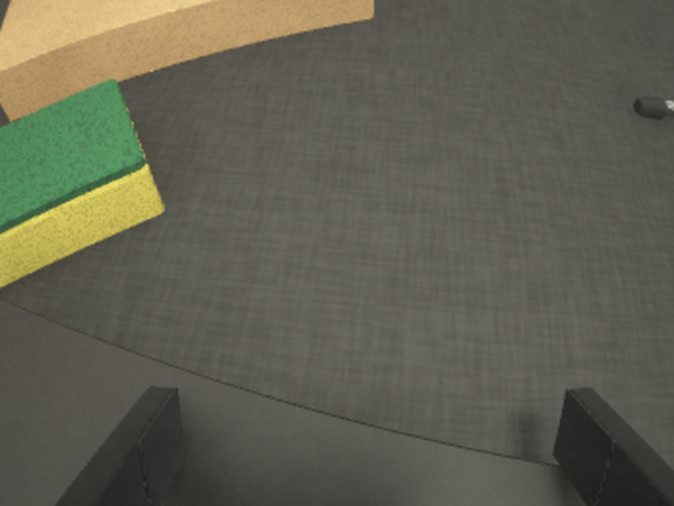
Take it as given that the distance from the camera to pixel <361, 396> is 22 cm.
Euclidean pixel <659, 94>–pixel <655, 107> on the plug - 5 cm.
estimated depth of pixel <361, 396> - 22 cm.
